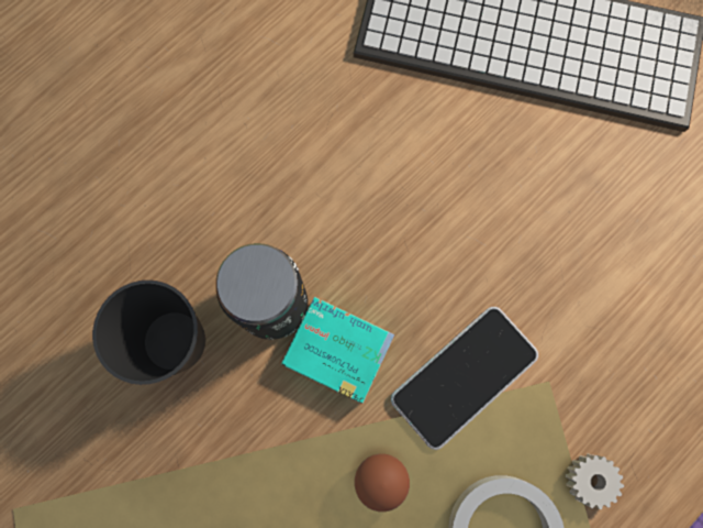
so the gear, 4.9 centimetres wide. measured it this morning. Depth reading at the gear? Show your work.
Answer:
Real size = 4.9 cm (as stated)
Opposite edges: (566, 474), (620, 487)
Apparent size = √((620 - 566)² + (487 - 474)²) = 56 px
Focal length ≈ 690 px
Distance from the camera = focal length · real size / apparent size = 690 · 4.9 / 56 = 60.4 cm
